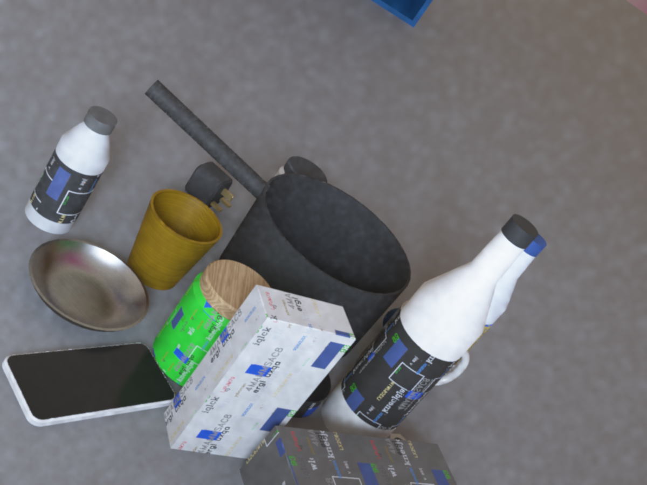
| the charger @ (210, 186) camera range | 1.145 m |
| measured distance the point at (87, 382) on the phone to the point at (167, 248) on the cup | 0.18 m |
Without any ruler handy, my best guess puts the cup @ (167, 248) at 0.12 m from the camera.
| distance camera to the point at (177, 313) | 0.886 m |
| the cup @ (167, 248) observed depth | 0.951 m |
